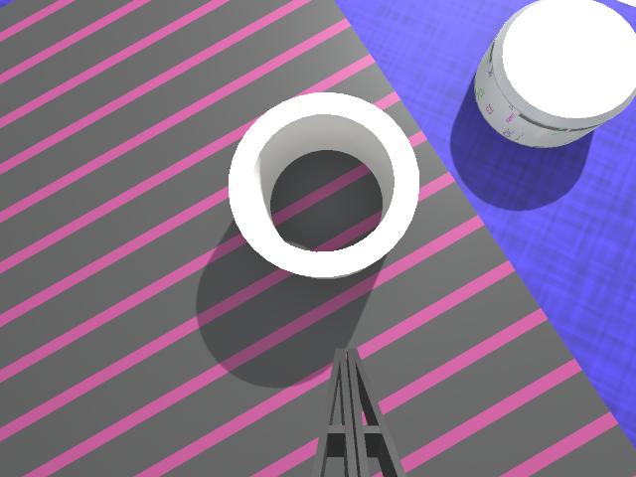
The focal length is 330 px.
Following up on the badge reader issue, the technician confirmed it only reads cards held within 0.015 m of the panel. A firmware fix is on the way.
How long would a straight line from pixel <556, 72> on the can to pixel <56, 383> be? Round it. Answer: 0.37 m or so.
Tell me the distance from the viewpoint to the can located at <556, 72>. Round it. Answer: Approximately 0.19 m.
